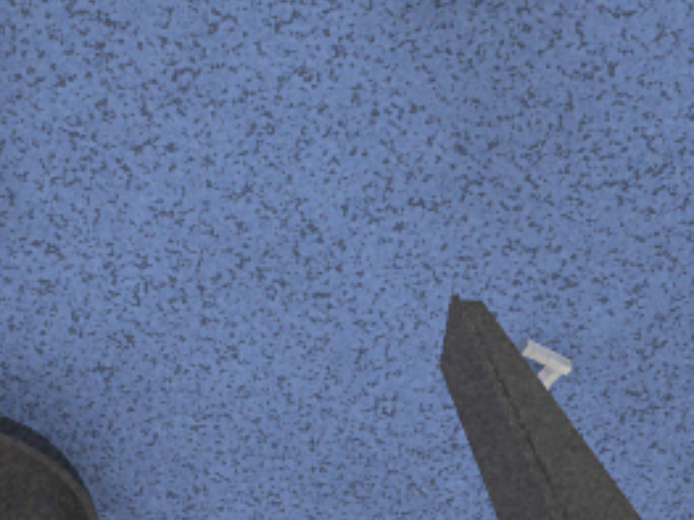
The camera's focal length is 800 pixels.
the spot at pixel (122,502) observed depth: 0.28 metres
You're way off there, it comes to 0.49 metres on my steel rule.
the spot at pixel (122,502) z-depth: 0.49 metres
